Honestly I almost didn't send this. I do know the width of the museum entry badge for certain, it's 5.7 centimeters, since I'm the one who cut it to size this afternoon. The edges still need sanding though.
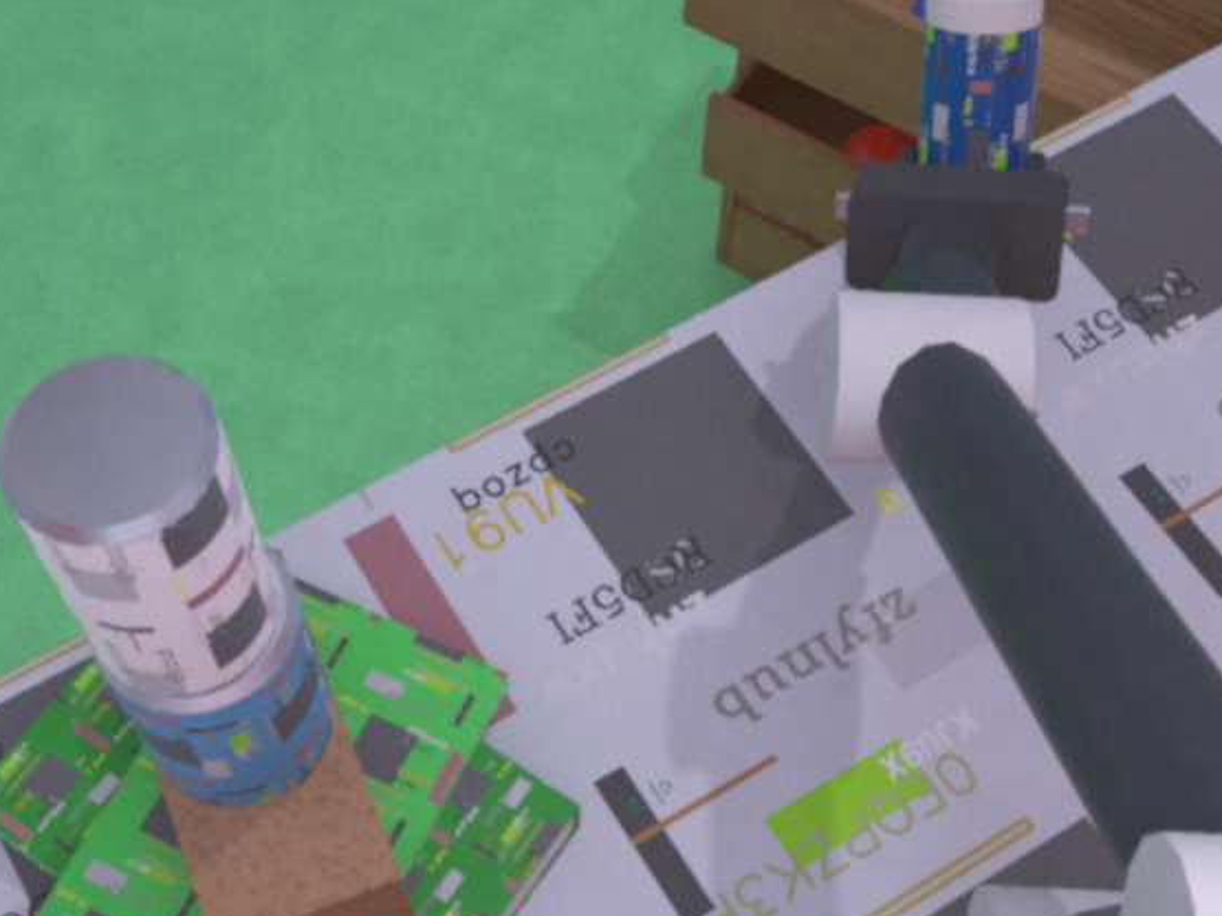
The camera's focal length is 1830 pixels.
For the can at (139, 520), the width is 6.2 centimeters.
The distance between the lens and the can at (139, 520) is 52.5 centimeters.
